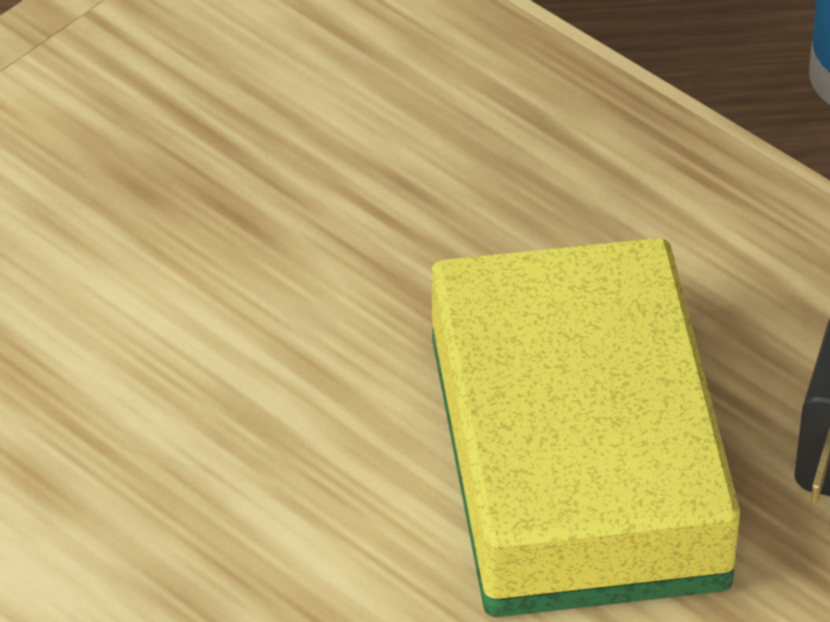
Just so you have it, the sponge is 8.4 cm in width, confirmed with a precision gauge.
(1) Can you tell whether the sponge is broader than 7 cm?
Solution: yes
